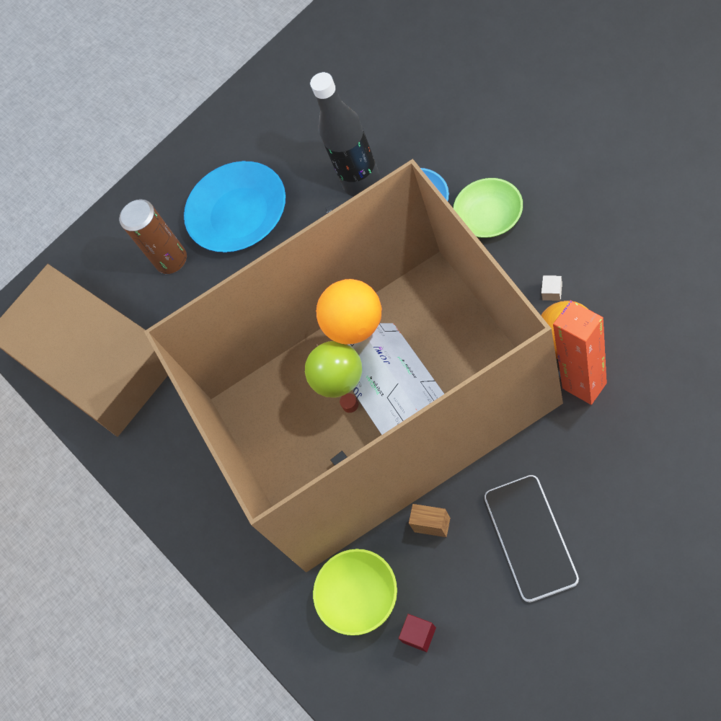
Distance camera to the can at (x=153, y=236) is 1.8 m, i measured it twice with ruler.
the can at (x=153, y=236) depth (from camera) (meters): 1.8
